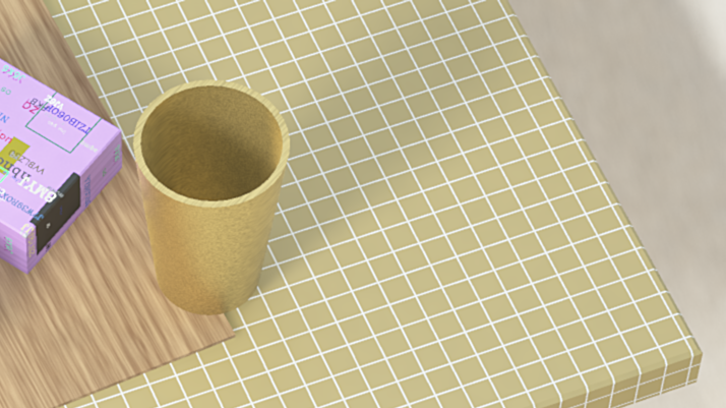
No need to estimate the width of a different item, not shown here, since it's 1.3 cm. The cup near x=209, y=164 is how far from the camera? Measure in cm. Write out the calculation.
True size ≈ 6.0 cm
Edges: (145, 208), (281, 184)
Size in pixels = sqrt((281 - 145)^2 + (208 - 184)^2) = 138 px
Focal length ≈ 3990 px
Distance = focal length * true size / size in pixels = 3990 * 6.0 / 138 = 173.5 cm
